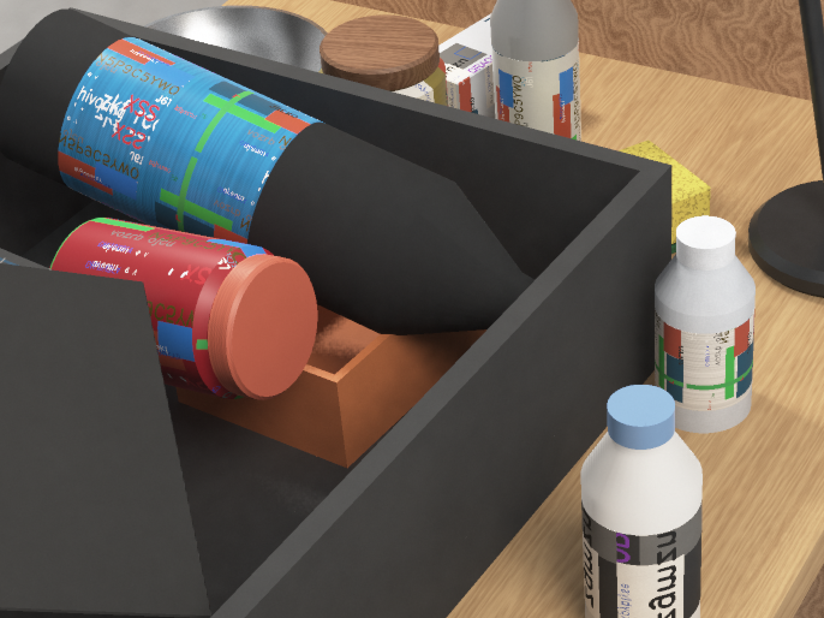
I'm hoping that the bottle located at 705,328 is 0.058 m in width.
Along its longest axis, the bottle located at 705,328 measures 0.116 m.
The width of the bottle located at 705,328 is 0.05 m.
